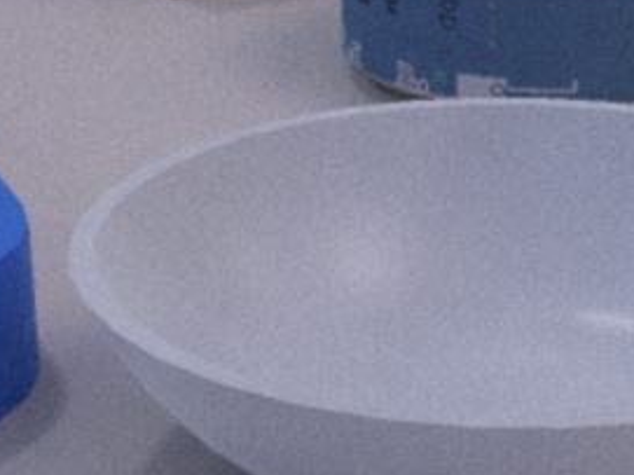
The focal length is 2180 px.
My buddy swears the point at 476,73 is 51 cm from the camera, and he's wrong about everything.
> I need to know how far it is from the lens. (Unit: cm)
40.3
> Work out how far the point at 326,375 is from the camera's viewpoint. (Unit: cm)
29.6
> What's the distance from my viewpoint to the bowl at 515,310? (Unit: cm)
31.1
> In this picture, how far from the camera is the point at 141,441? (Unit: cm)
28.8
